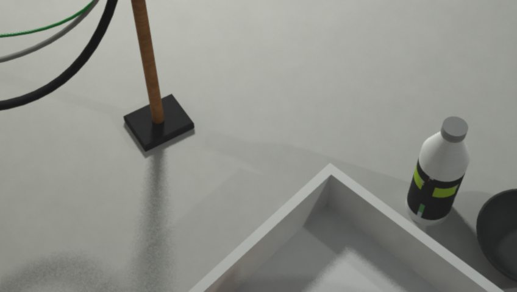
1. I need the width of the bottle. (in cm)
5.8cm
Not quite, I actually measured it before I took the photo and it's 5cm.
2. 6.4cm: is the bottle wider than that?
no
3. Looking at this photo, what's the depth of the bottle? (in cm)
79.4cm
